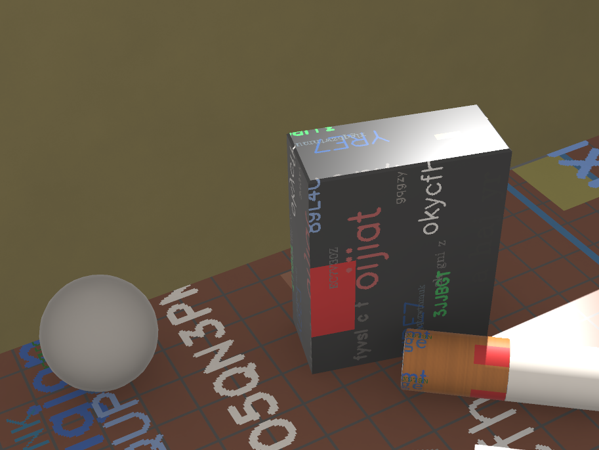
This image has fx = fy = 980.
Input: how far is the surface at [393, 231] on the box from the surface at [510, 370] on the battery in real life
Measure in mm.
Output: 60 mm.
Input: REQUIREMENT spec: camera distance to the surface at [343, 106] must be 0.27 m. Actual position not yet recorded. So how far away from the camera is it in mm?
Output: 611 mm.
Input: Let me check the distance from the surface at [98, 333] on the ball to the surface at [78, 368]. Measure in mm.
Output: 14 mm.
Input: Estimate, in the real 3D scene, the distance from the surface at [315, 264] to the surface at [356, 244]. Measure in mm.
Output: 15 mm.
